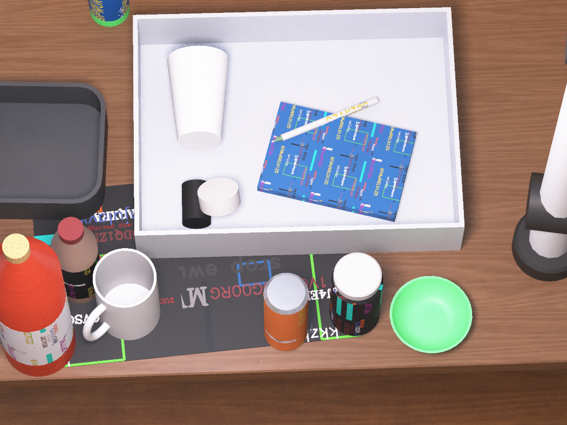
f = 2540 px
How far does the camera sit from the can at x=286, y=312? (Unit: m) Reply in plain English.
Around 2.97 meters.

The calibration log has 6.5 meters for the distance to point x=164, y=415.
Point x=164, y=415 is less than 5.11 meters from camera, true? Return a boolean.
False

